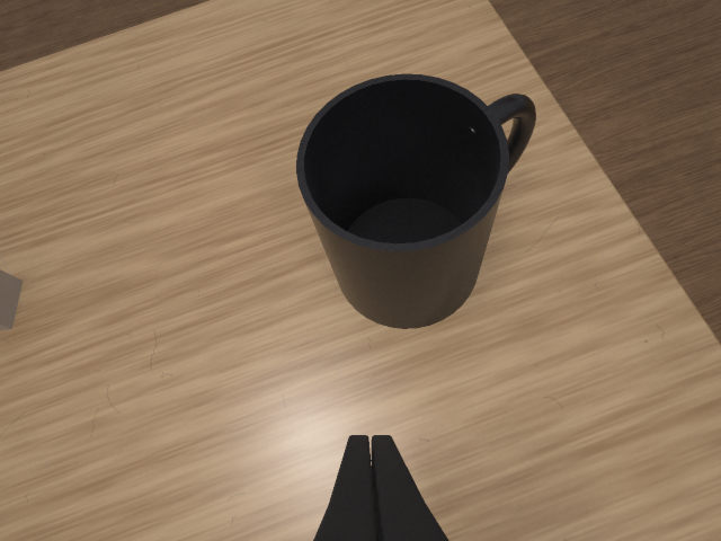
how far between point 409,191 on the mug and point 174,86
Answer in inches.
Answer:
7.4in
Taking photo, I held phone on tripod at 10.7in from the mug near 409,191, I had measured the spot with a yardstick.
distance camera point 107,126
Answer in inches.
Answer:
13in
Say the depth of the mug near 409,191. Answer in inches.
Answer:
10.7in
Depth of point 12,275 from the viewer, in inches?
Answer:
11.5in
